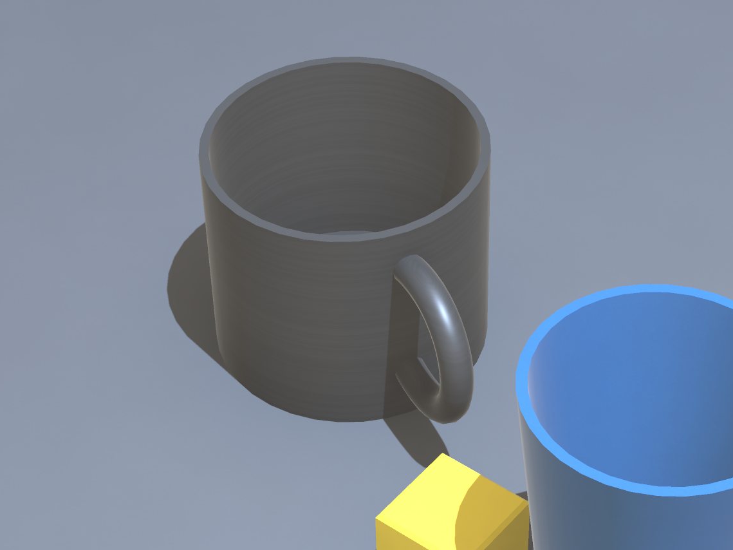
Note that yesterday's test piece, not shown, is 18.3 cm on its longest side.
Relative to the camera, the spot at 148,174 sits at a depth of 75.6 cm.
